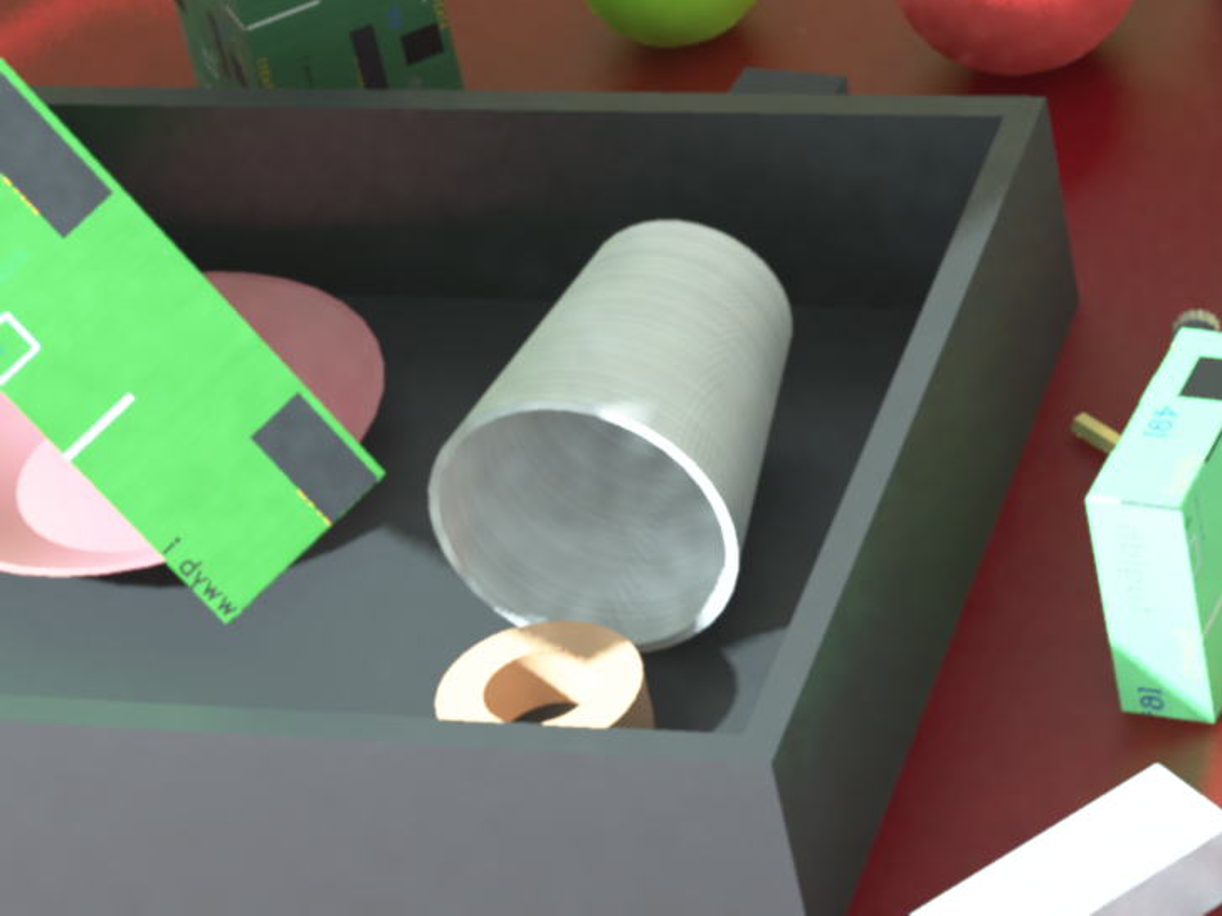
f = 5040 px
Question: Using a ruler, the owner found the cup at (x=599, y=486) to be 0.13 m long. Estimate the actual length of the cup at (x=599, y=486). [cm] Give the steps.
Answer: Actual span = 13.0 cm, as given
Answer: 13.0 cm
